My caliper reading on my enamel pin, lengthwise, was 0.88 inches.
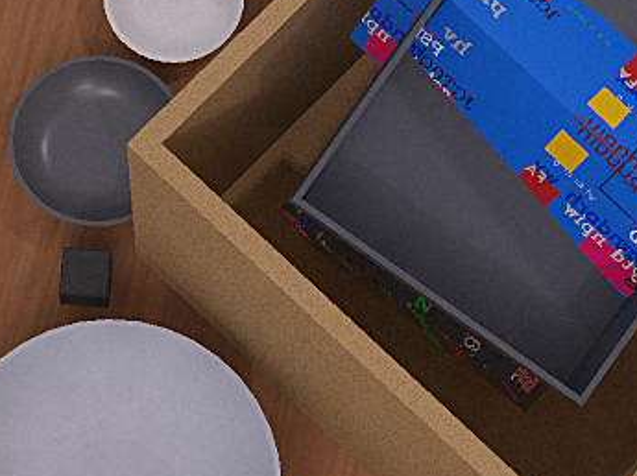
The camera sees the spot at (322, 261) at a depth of 50.8 inches.
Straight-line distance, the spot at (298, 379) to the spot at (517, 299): 5.8 inches.
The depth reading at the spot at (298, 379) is 47.4 inches.
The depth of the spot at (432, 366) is 50.3 inches.
